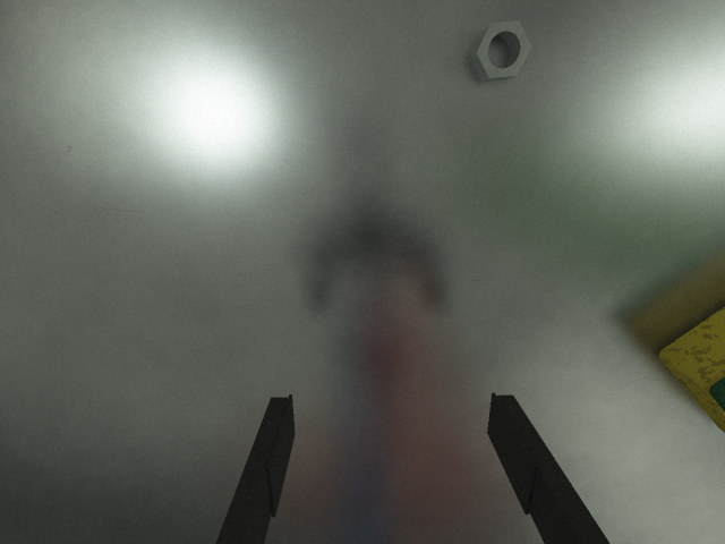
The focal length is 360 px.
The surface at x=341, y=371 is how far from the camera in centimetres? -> 17.3
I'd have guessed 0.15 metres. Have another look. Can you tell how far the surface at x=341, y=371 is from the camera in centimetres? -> 17.3
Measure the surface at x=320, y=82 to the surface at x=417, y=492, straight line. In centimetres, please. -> 20.7
